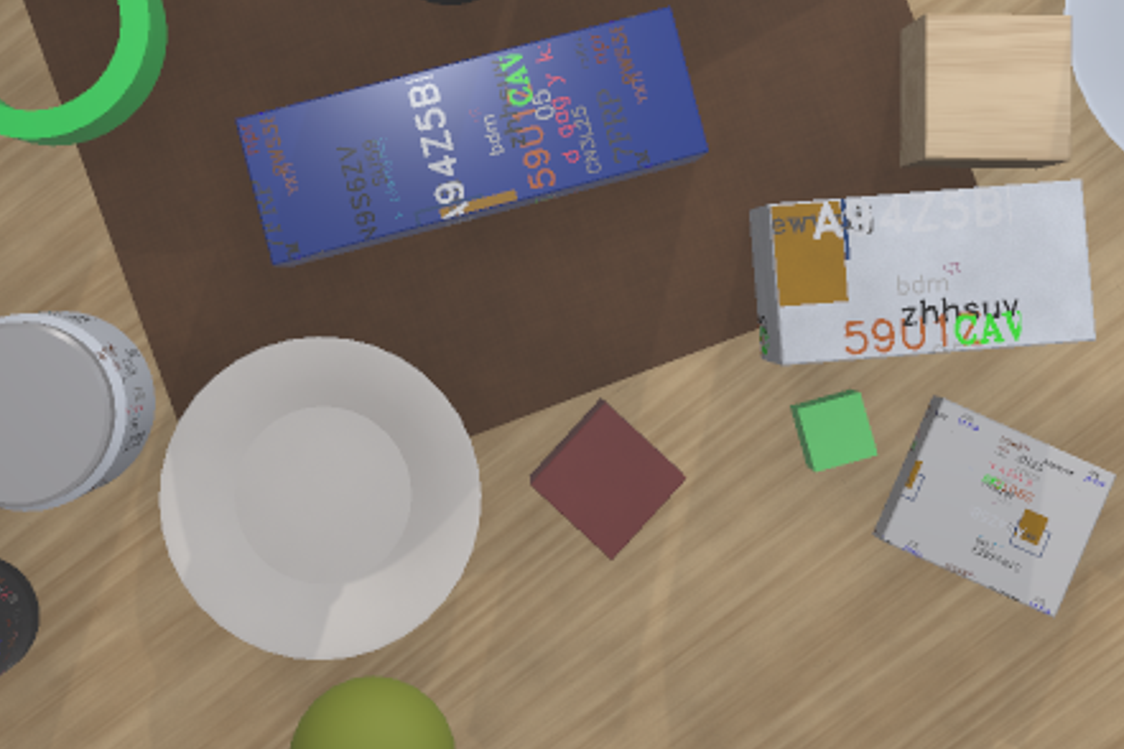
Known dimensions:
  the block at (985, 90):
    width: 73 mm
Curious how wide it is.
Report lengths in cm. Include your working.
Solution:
Physical size ≈ 7.3 cm, as given
So the width is 7.3 cm.
